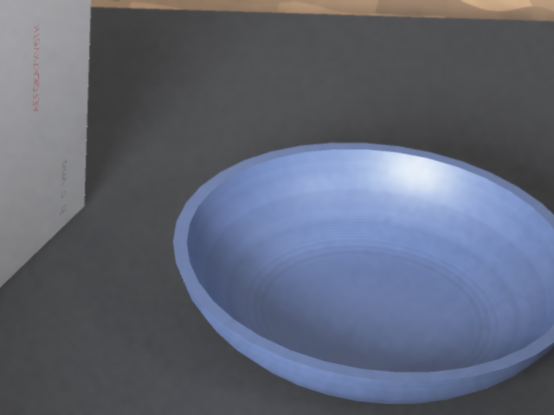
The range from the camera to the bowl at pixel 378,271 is 17.6 in.
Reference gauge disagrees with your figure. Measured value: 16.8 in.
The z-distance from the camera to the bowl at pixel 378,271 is 16.8 in.
